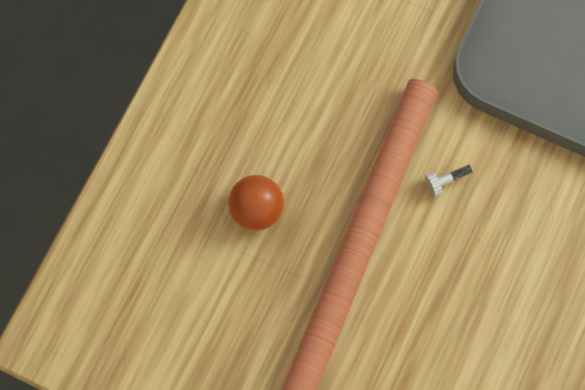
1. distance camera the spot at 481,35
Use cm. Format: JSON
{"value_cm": 106.7}
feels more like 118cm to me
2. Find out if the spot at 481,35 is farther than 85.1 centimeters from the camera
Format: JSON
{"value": true}
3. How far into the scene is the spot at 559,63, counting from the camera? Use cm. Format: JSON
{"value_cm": 106.1}
